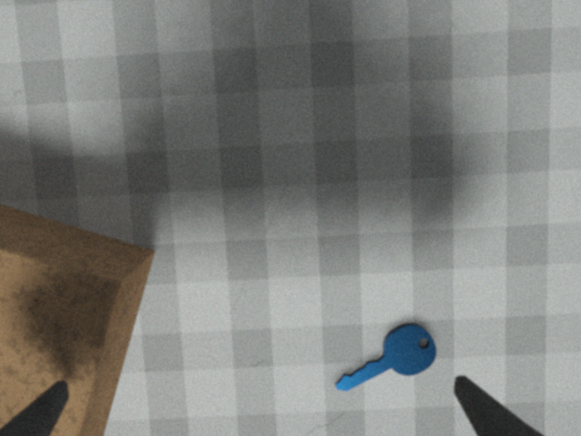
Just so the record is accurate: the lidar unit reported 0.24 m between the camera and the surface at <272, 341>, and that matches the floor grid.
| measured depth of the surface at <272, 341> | 0.24 m |
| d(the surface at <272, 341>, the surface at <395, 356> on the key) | 0.05 m |
